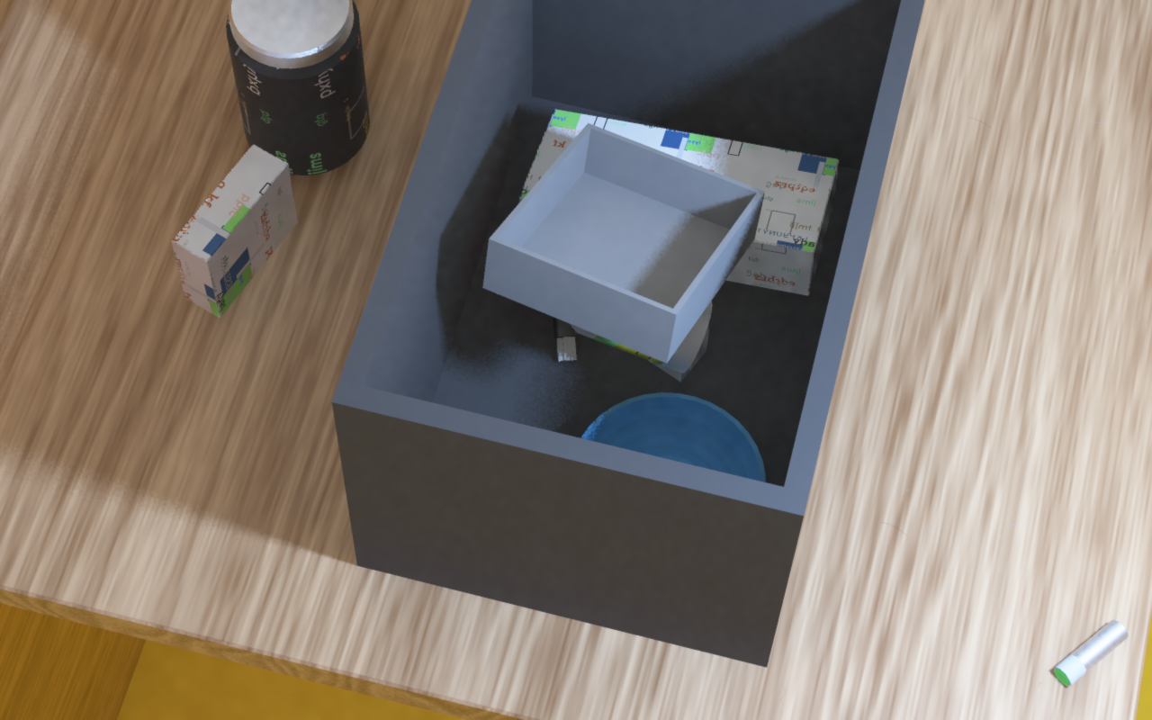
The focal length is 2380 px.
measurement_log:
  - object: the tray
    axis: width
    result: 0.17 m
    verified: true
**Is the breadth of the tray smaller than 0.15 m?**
No

